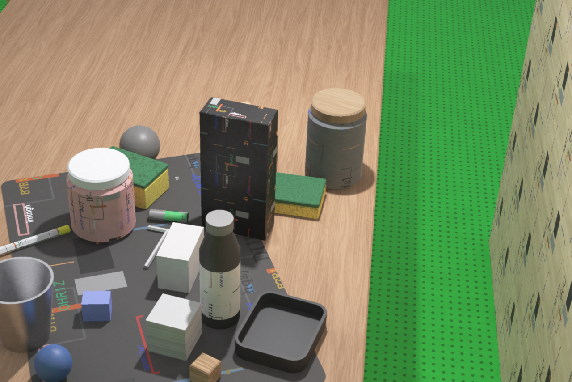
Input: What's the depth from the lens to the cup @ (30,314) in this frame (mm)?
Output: Depth: 1058 mm.
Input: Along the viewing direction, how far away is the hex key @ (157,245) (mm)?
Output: Its depth is about 1247 mm.
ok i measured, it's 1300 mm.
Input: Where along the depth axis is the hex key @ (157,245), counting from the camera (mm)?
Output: 1300 mm.
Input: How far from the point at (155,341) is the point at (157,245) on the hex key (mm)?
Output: I get 191 mm.
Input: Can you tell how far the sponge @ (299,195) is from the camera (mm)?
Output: The camera is 1370 mm from the sponge @ (299,195).
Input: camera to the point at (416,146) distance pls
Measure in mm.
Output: Depth: 2832 mm.
